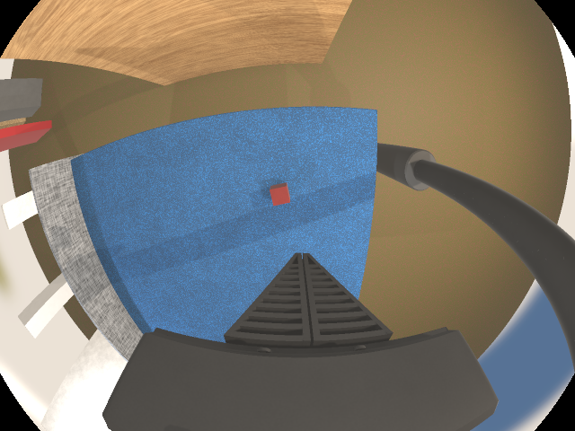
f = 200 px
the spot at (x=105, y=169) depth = 0.375 m
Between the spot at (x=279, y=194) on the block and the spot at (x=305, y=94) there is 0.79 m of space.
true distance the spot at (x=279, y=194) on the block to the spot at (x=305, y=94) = 0.79 m
